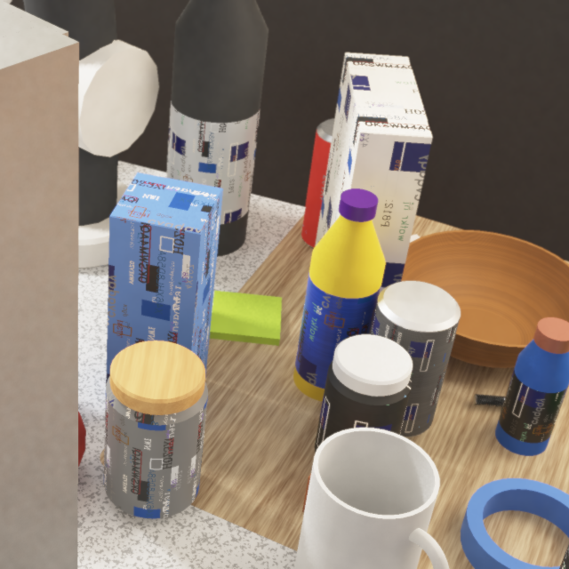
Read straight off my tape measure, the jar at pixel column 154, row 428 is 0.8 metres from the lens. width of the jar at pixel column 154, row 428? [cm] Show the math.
Depth ≈ 80.0 cm (your figure)
Endpoints: (105, 428), (204, 430)
Apparent size = √((204 - 105)² + (430 - 428)²) = 99 px
Focal length ≈ 1090 px
Physical size = depth × apparent size / focal length = 80.0 × 99 / 1090 = 7.3 cm
